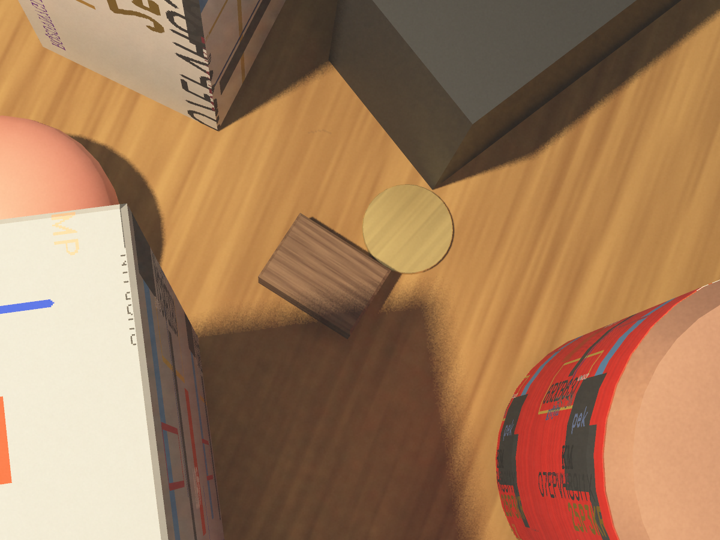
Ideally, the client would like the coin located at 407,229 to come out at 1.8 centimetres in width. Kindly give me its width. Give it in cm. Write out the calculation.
Depth ~ 32.3 cm
Edges: (370, 203), (444, 254)
Span in the image = sqrt((444 - 370)**2 + (254 - 203)**2) = 90 px
Focal length ~ 1180 px
Real span = depth * span in the image / focal length = 32.3 * 90 / 1180 = 2.5 cm
